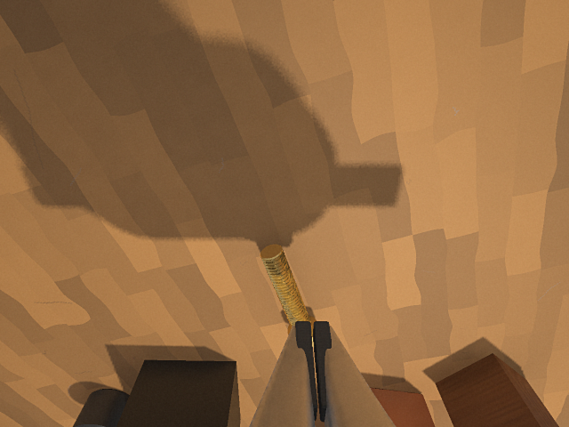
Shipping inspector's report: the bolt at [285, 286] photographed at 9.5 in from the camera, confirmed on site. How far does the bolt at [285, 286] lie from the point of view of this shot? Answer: 9.5 in
